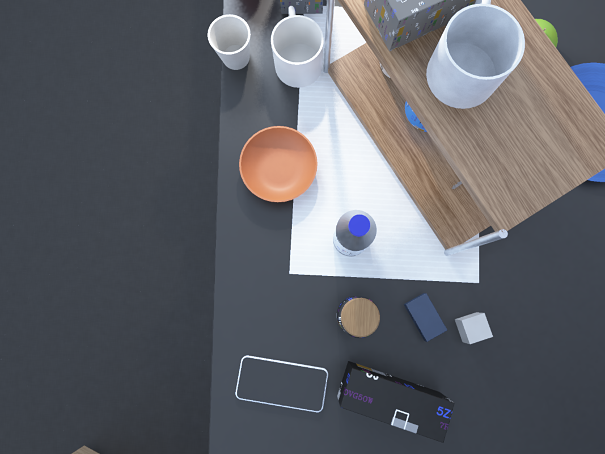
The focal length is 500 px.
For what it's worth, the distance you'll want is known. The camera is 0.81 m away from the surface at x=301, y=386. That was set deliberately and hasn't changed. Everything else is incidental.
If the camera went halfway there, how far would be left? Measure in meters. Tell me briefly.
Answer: That would be 0.405 m.
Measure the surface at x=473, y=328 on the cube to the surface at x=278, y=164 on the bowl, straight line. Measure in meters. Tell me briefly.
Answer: It comes to 0.425 m.
